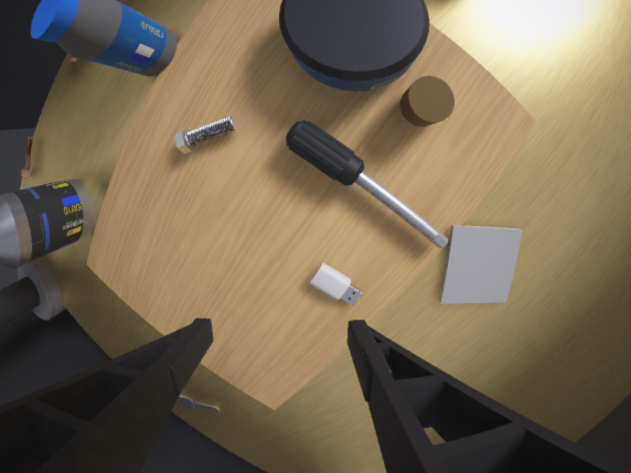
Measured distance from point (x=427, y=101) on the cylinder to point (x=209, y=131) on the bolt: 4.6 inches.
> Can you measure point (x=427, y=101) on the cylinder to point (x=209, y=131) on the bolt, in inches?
Using the given value, 4.6 inches.
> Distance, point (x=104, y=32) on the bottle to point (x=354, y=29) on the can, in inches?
Straight line: 4.7 inches.
